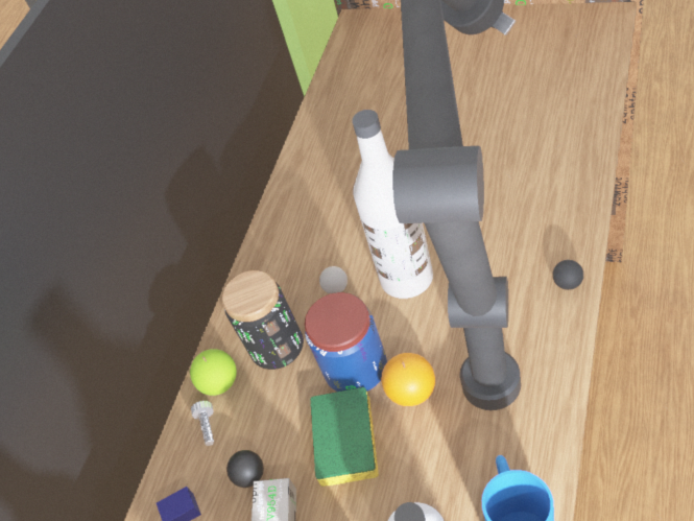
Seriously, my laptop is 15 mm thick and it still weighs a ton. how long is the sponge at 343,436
116 mm
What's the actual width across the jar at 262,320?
73 mm
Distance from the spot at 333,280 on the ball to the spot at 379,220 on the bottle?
160 mm
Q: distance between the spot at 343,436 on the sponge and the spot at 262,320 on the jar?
176 mm
